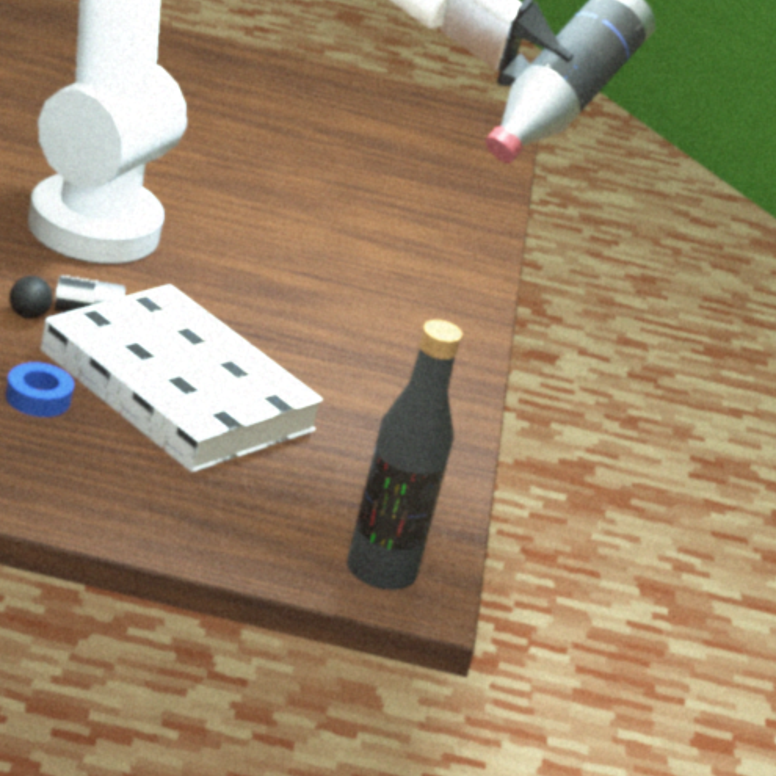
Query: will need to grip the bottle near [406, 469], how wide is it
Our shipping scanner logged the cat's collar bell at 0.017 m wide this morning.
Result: Around 0.06 m.
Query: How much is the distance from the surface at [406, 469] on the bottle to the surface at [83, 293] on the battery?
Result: Around 0.45 m.
